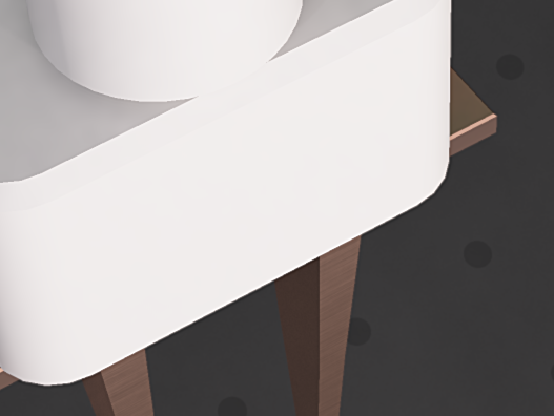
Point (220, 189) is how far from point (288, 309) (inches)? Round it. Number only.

4

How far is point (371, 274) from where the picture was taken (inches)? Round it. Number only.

27

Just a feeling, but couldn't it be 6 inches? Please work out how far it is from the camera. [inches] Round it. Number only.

27

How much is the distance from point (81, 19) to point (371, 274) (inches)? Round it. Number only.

14

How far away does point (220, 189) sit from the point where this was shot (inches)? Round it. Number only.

14

